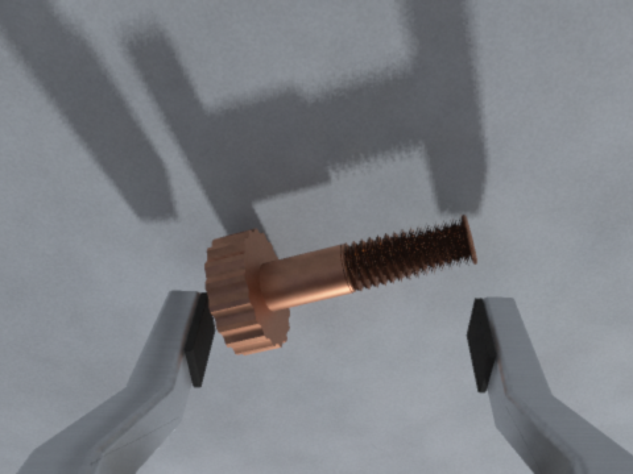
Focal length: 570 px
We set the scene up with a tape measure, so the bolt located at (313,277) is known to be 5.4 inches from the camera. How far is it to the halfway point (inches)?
2.7 inches
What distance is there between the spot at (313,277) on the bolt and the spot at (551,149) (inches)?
2.6 inches
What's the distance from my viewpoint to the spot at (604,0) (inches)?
4.5 inches
